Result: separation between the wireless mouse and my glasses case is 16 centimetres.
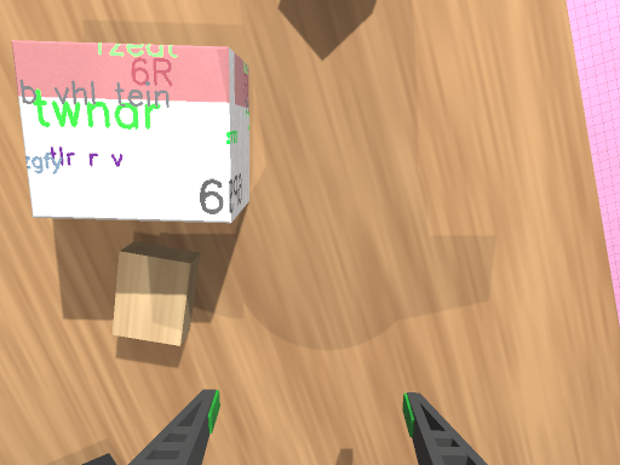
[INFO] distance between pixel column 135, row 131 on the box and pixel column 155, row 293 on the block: 7.7 centimetres
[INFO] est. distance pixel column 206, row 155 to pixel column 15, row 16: 11.2 centimetres
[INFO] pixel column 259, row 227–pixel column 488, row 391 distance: 14.1 centimetres
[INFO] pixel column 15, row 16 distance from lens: 18 centimetres
